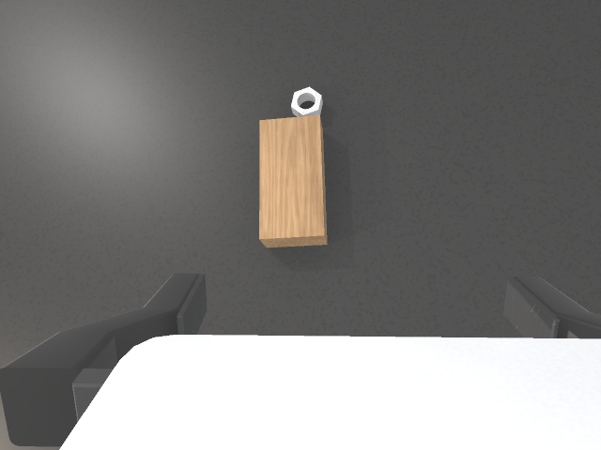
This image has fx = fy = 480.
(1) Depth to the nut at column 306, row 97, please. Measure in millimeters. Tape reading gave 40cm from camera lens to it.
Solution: 400 mm
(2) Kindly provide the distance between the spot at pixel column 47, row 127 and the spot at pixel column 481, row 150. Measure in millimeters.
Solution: 376 mm
